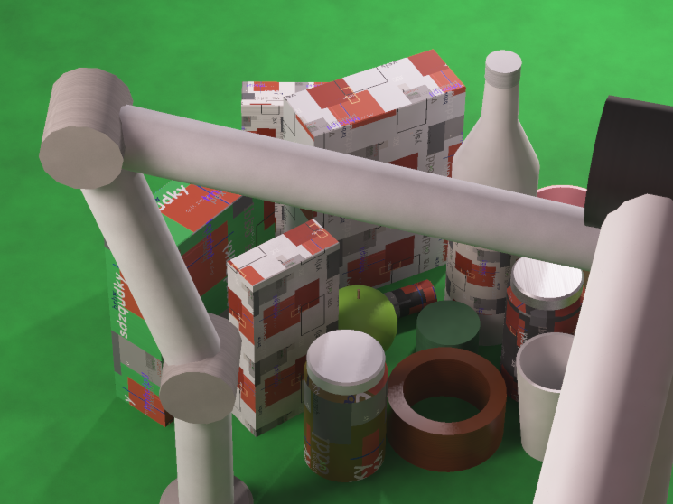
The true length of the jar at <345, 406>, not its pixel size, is 14 cm.
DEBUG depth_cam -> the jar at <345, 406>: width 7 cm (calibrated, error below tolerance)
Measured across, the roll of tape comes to 10 cm.
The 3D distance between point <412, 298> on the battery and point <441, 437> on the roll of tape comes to 20 cm.
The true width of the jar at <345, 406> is 7 cm.
